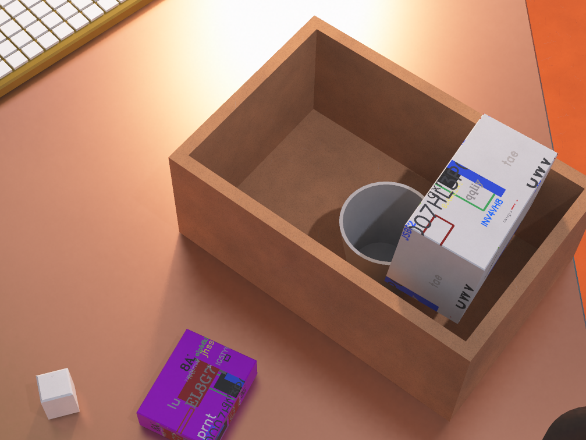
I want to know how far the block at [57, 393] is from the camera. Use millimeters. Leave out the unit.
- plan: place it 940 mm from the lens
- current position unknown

913

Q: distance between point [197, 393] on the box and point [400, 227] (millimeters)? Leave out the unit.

235

